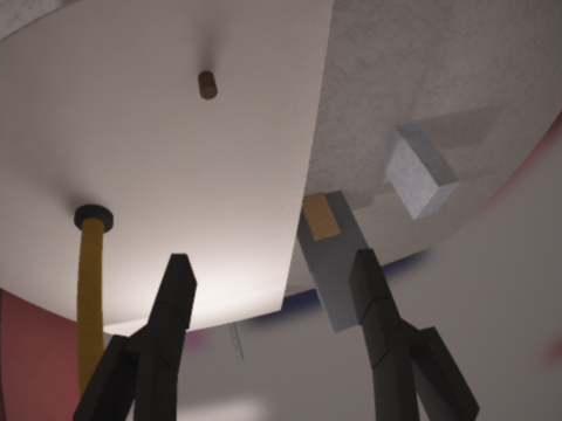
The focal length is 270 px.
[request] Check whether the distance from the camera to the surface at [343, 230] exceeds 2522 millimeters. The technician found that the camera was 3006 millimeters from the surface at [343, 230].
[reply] Yes
